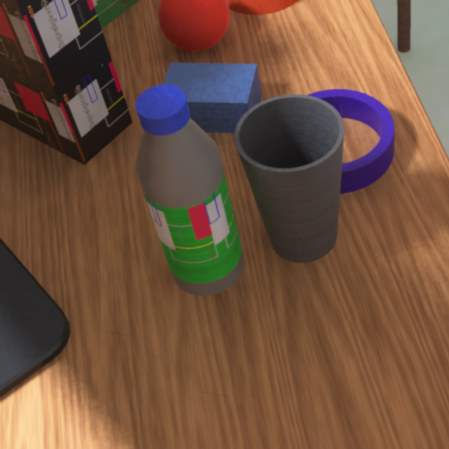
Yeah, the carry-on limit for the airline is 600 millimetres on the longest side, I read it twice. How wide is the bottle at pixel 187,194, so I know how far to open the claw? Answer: ~52 millimetres.
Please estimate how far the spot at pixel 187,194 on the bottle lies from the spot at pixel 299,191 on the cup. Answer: ~72 millimetres.
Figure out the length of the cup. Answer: ~118 millimetres.
